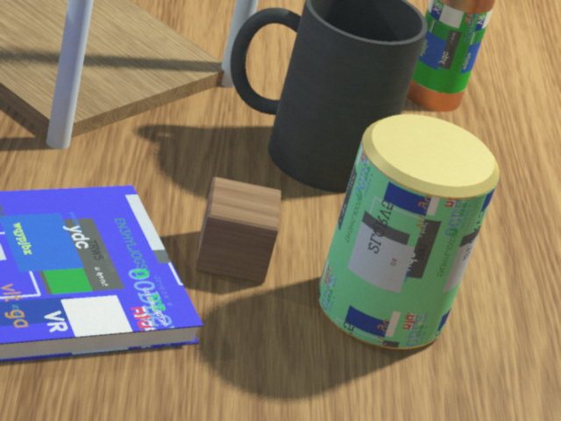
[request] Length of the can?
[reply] approximately 12.6 centimeters
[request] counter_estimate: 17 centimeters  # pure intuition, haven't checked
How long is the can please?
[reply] approximately 12.6 centimeters
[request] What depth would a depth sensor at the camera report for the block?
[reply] approximately 80.7 centimeters
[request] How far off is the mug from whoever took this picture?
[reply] approximately 87.8 centimeters
